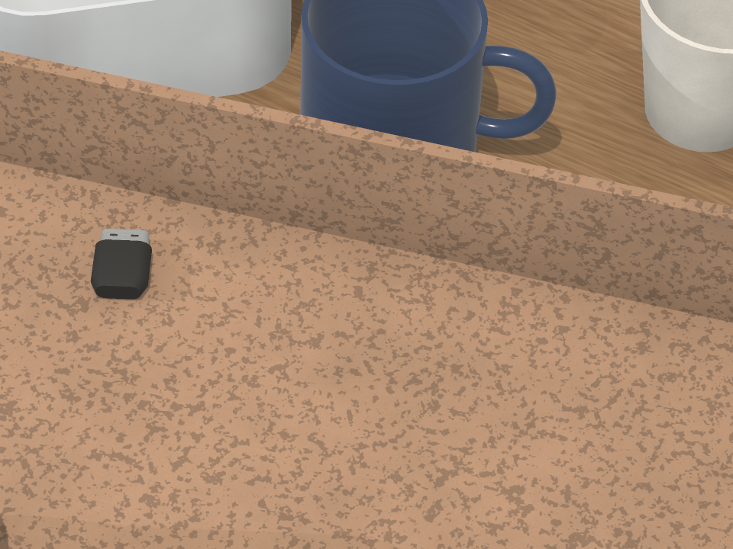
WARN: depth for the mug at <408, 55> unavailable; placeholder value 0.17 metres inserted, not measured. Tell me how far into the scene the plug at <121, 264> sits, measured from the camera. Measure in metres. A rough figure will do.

1.15 metres.

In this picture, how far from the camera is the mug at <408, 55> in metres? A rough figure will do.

1.23 metres.

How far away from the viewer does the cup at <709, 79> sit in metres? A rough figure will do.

1.17 metres.

